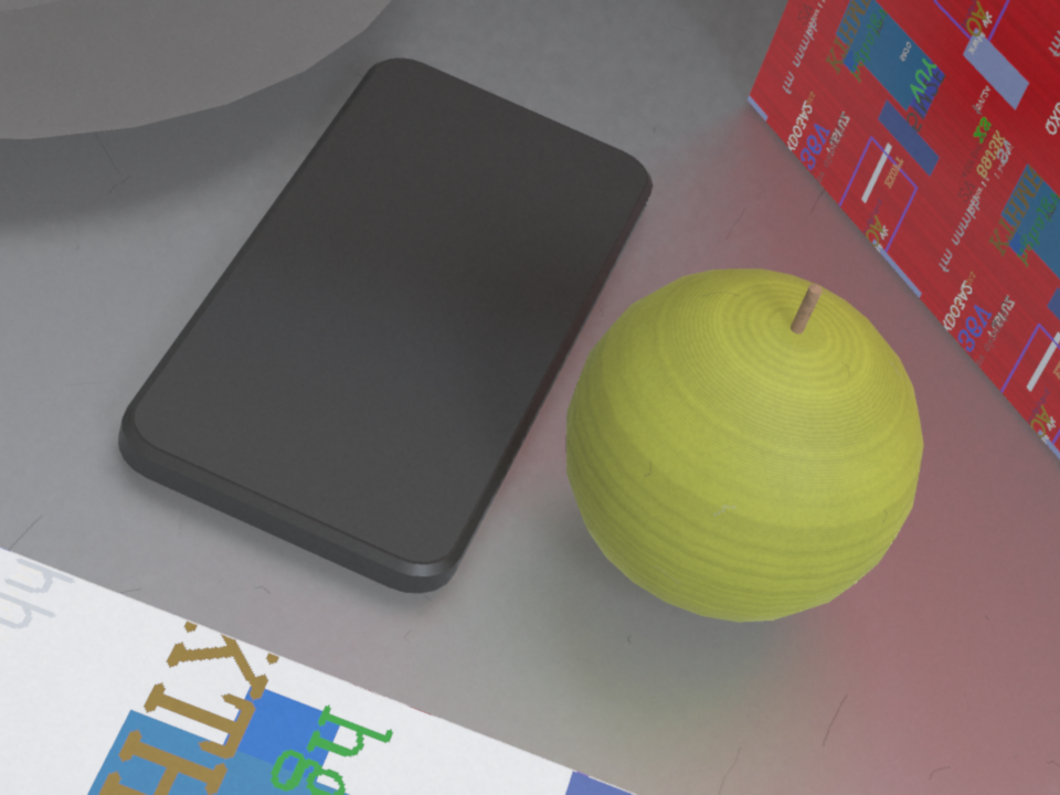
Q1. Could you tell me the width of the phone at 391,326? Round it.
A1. ~0.07 m

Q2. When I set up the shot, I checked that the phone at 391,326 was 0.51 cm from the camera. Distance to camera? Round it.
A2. Roughly 0.51 m. The 0.51 cm figure must have the wrong number or unit.

